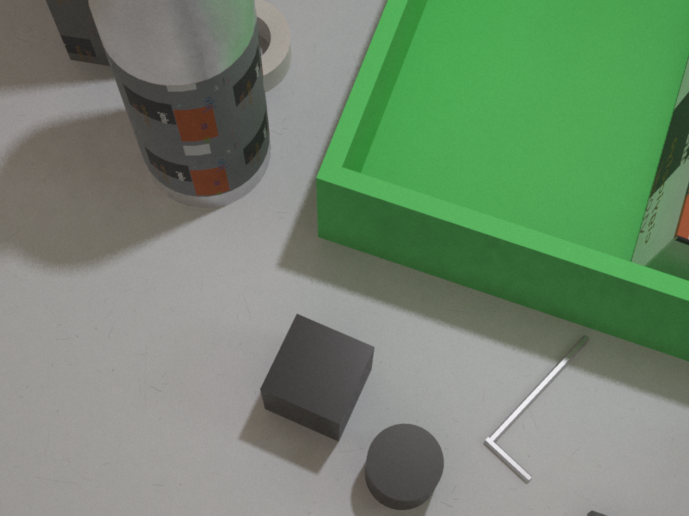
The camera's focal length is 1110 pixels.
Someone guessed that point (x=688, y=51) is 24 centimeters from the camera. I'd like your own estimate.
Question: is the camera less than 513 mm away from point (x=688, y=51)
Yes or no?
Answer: no

